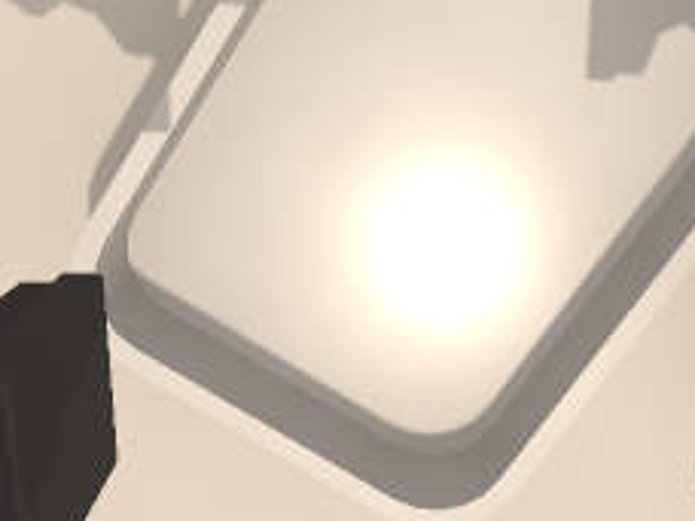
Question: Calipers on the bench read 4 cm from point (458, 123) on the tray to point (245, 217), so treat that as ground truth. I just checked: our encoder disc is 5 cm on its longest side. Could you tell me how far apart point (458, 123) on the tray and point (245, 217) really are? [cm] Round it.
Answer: 4

